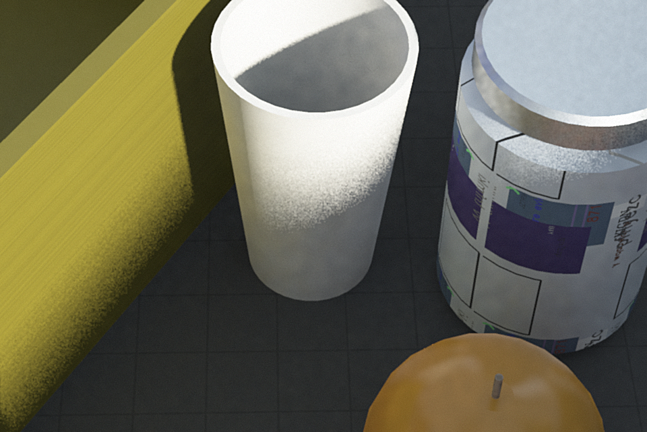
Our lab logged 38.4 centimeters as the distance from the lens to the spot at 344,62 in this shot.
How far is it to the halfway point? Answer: Going by the figure you gave, it's 19.2 centimeters.
